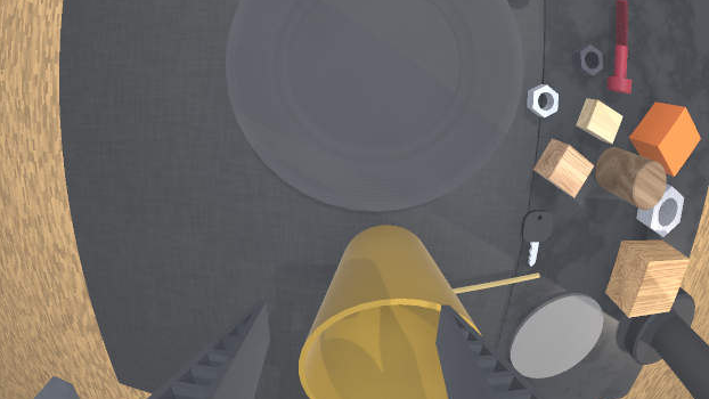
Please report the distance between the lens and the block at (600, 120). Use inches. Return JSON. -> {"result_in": 8.3}
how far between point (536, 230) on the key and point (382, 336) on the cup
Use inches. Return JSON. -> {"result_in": 5.4}
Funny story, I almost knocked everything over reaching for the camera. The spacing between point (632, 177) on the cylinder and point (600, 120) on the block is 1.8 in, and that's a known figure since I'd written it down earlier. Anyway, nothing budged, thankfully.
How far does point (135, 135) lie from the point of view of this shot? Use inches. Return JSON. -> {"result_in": 9.7}
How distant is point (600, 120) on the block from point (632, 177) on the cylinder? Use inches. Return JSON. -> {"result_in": 1.8}
